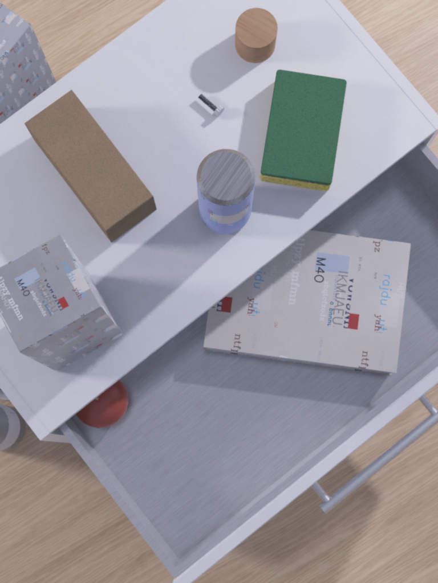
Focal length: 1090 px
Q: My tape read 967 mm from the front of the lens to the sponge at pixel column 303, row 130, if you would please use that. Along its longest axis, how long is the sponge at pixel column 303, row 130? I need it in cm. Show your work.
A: Distance = 96.7 cm (as stated)
Endpoints: (294, 186), (312, 74)
Size in pixels = √((312 - 294)² + (186 - 74)²) = 113 px
Physical size = distance · size in pixels / focal length = 96.7 · 113 / 1090 = 10.0 cm
